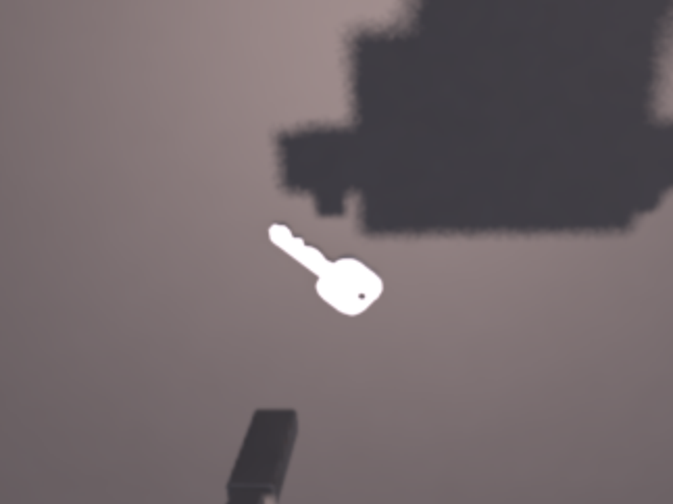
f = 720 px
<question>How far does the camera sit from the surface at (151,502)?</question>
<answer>342 millimeters</answer>
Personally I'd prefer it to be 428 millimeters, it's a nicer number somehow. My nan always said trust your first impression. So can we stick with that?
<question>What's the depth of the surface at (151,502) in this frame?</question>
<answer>342 millimeters</answer>
